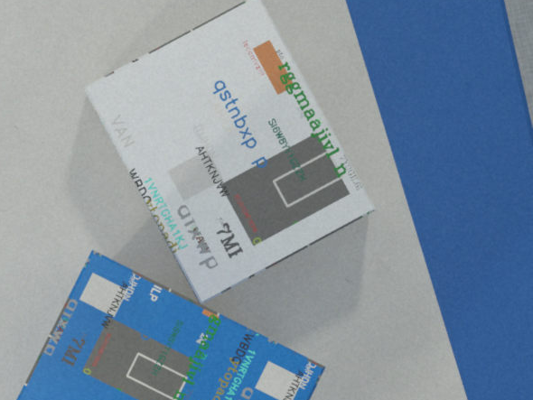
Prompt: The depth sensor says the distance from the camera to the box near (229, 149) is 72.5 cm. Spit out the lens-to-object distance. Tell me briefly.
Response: Seen from the camera, the box near (229, 149) lies at a depth of 72.5 cm.

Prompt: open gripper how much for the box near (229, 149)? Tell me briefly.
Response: Edge to edge, the box near (229, 149) spans 7 cm.

